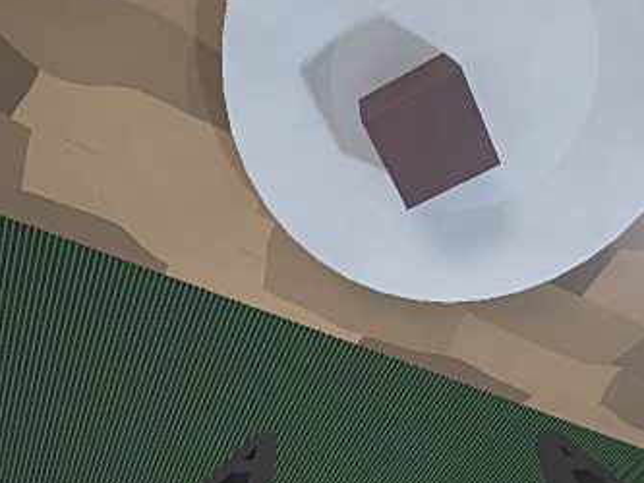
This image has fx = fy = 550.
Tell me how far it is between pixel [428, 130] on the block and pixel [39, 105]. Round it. about 21 cm
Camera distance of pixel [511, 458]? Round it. about 167 cm
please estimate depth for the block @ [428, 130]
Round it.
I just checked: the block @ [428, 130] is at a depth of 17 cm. 17 cm
